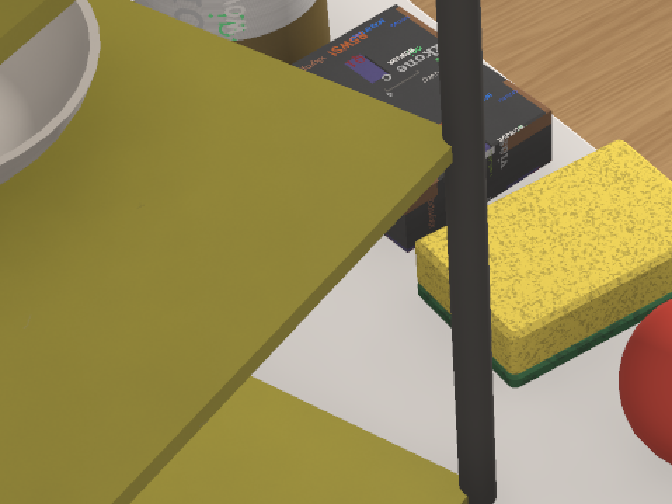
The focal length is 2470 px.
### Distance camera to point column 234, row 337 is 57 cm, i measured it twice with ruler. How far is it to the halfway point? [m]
0.285 metres

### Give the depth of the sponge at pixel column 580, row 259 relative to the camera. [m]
about 0.745 metres

